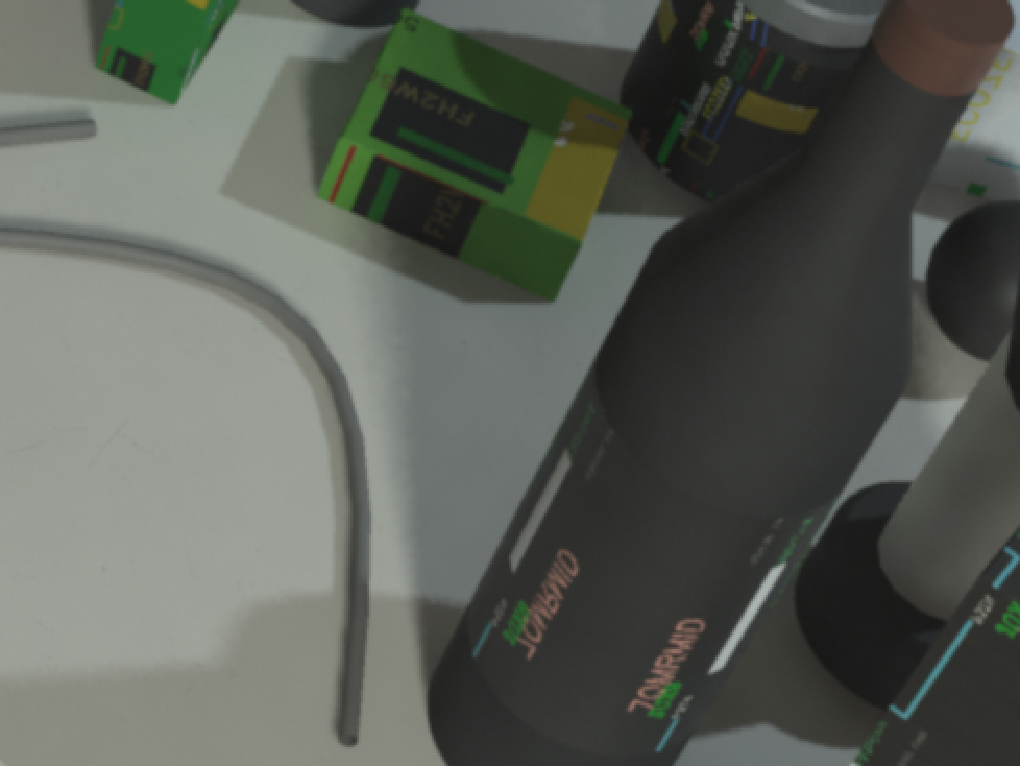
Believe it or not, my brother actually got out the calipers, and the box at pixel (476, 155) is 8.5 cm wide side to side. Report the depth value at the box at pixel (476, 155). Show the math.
True span = 8.5 cm (your figure)
Edge pixels: (356, 100), (595, 206)
Span in the image = √((595 − 356)² + (206 − 100)²) = 261 px
Focal length ≈ 3460 px
Depth = focal length × true span ÷ span in the image = 3460 × 8.5 ÷ 261 = 112.7 cm
